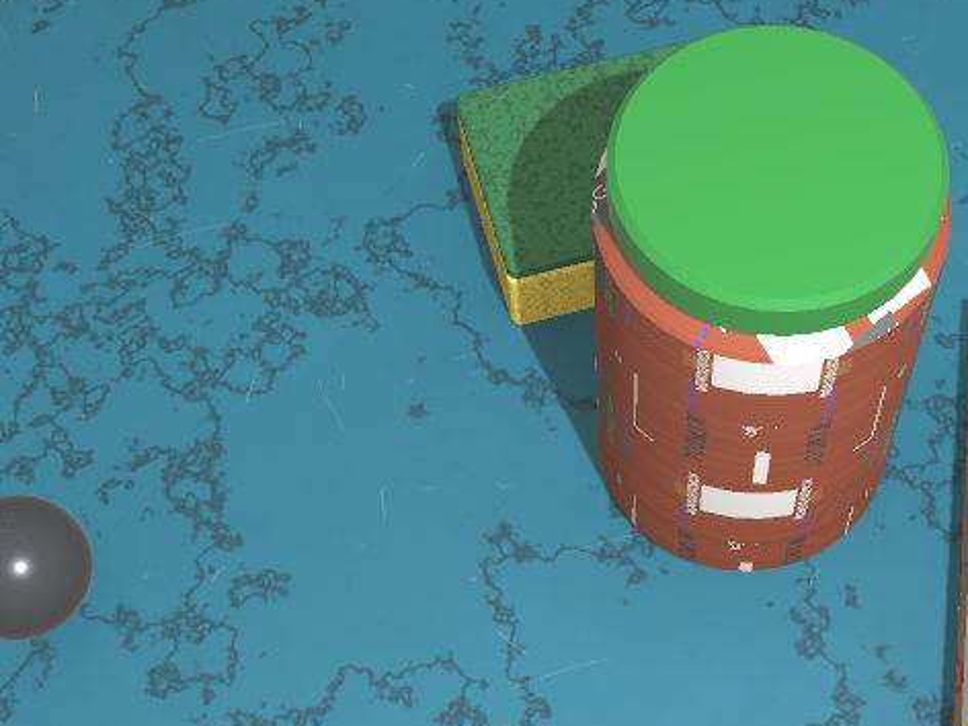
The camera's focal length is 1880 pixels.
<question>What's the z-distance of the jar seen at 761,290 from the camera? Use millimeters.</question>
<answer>407</answer>
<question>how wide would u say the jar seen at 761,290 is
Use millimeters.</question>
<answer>80</answer>
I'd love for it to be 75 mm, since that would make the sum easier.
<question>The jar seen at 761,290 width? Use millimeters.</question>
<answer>80</answer>
